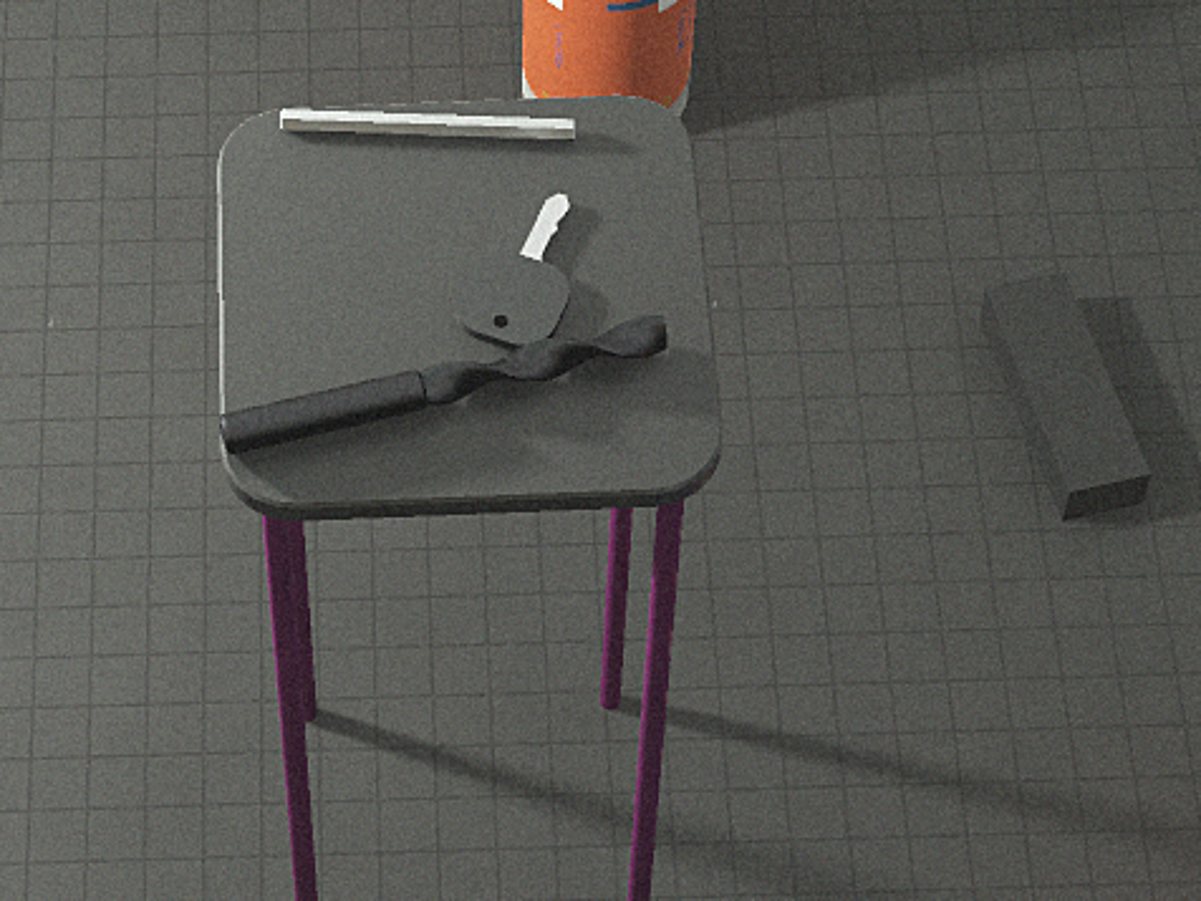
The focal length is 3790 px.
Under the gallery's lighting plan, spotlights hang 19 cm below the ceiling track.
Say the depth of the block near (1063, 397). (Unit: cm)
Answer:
About 130.9 cm
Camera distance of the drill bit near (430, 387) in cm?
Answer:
About 95.4 cm
